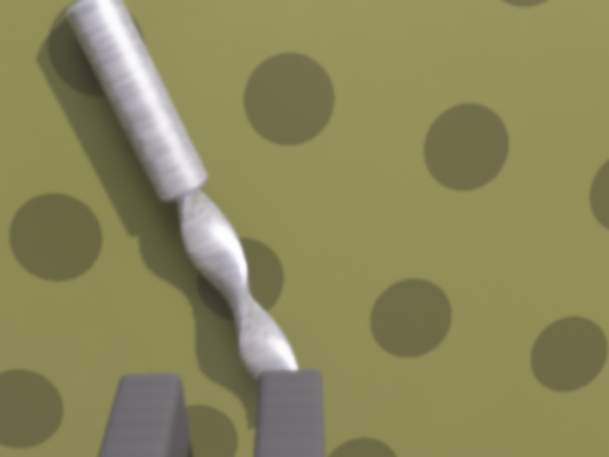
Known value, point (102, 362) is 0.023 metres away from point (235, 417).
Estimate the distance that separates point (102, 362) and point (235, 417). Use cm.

2.3

